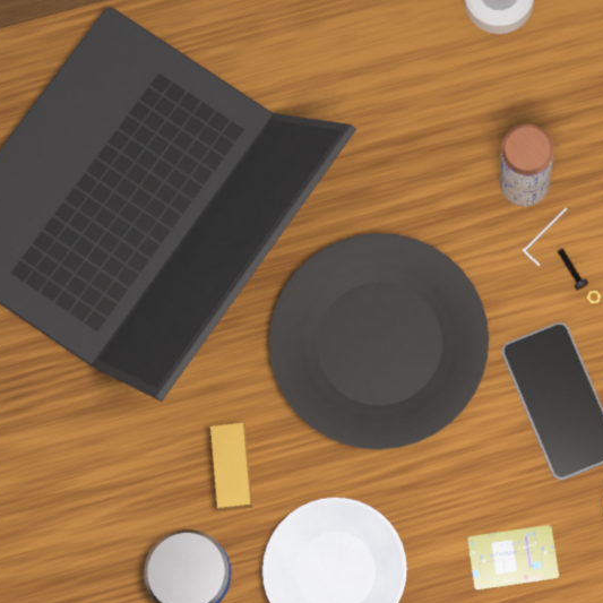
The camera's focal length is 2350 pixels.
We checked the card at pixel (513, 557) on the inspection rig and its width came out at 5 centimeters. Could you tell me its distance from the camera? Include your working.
Actual size = 5.0 cm, as given
Endpoints: (509, 530), (517, 583)
Apparent size = sqrt((517 - 509)^2 + (583 - 530)^2) = 54 px
Distance from the camera = focal length * actual size / apparent size = 2350 * 5.0 / 54 = 217.6 cm
